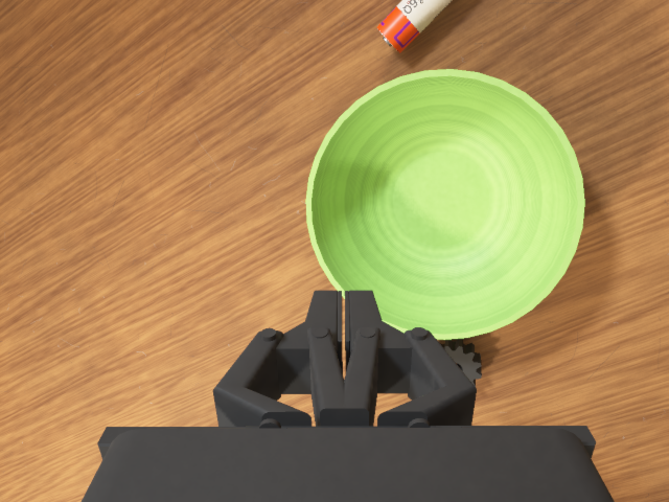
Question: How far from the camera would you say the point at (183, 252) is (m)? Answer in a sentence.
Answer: The distance from the camera to the point at (183, 252) is 0.341 meters.

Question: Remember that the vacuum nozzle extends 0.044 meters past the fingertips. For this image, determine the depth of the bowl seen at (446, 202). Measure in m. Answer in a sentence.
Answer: The range from the camera to the bowl seen at (446, 202) is 0.284 meters.

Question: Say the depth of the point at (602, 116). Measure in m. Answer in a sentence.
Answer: The depth of the point at (602, 116) is 0.258 meters.

